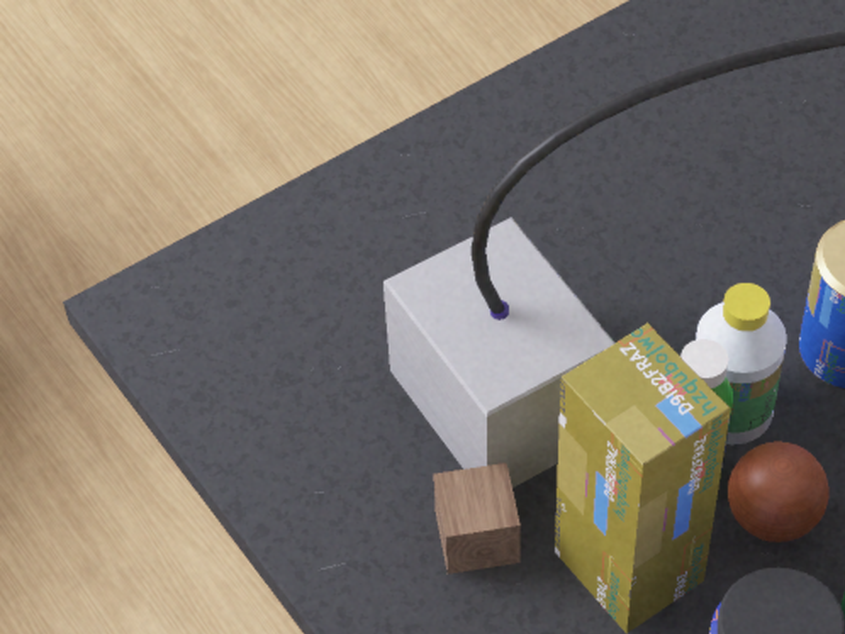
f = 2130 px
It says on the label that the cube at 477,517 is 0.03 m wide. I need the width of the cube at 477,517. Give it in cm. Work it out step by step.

Actual size = 3.0 cm (your figure)
No estimate is needed, so the answer is 3.0 cm.
